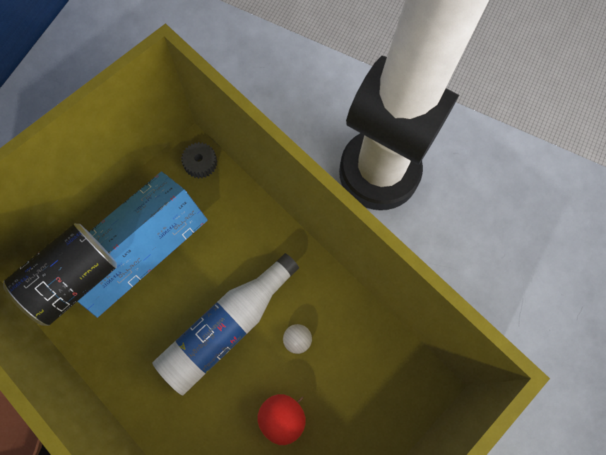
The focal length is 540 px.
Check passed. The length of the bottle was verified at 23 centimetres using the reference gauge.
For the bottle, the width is 5.9 centimetres.
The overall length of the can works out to 11.1 centimetres.
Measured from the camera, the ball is 73.3 centimetres away.
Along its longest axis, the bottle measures 23 centimetres.
